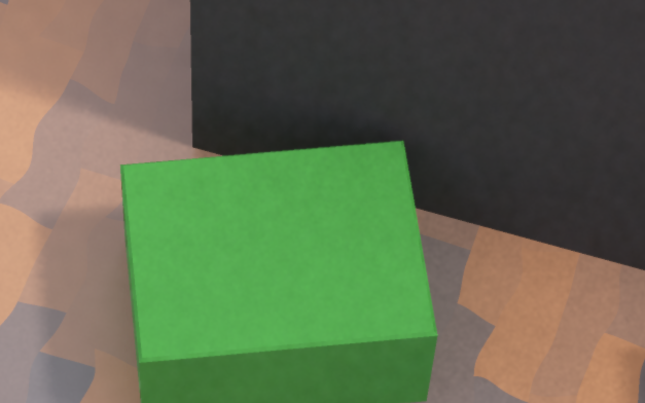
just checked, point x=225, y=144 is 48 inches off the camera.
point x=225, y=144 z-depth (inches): 48
